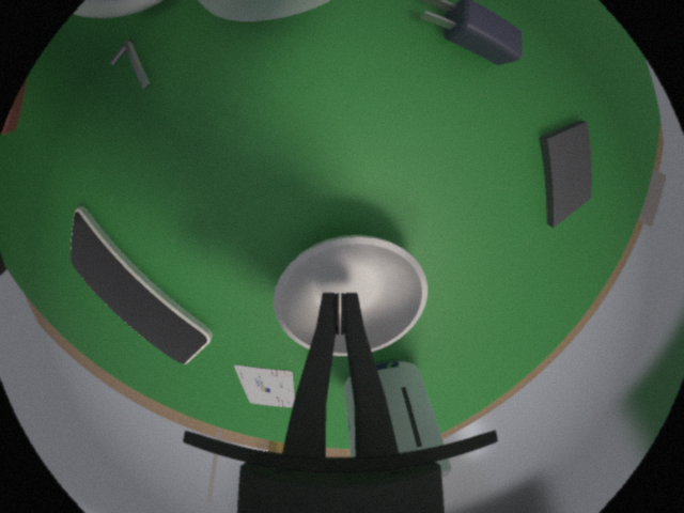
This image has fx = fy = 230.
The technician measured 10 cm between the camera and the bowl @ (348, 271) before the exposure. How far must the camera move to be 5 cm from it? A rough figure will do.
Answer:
5 cm
